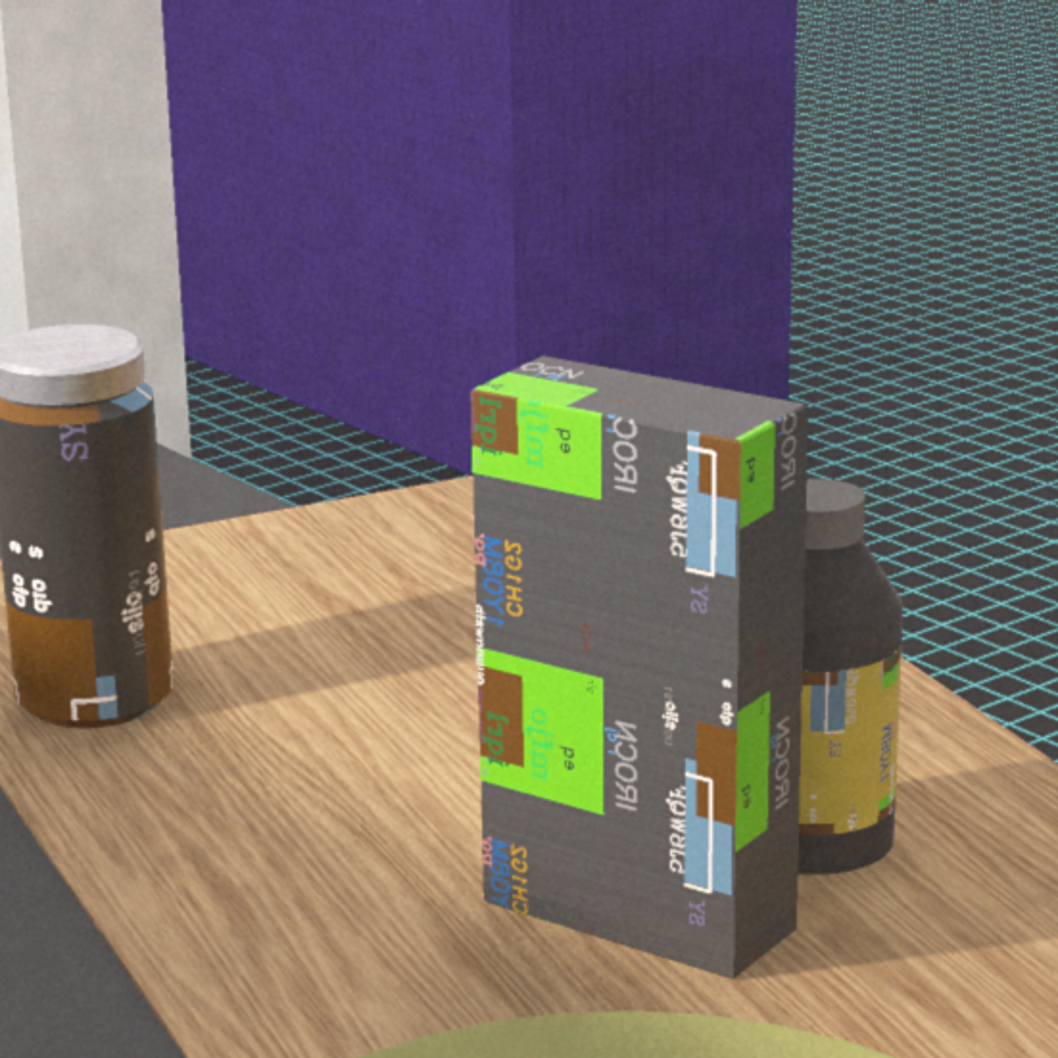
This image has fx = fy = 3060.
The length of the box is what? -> approx. 18.2 cm
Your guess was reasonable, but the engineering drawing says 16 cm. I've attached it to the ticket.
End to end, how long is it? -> 16 cm
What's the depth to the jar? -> approx. 97.8 cm
